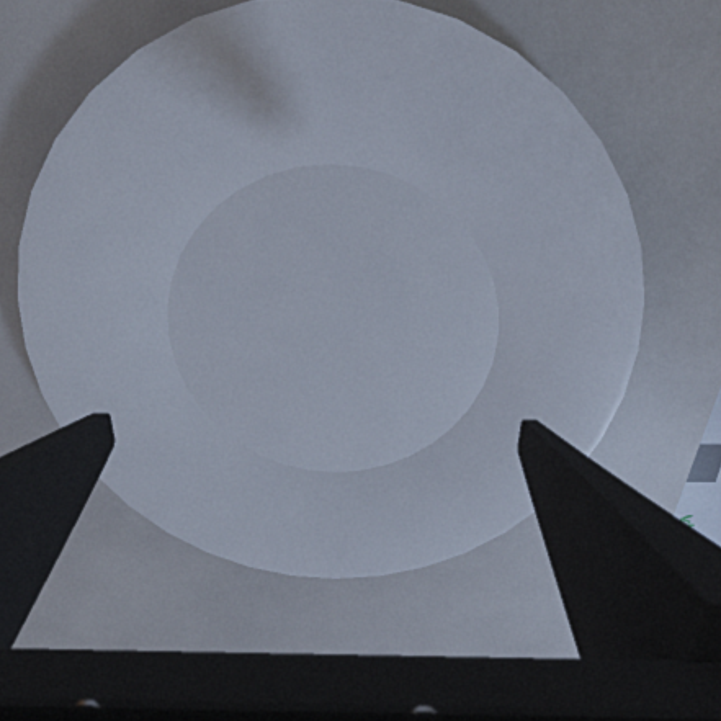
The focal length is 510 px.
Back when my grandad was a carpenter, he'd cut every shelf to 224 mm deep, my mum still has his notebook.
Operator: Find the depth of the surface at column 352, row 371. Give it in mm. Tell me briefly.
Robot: Roughly 196 mm.
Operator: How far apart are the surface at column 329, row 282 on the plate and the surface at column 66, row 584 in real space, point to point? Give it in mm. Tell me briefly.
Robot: roughly 197 mm
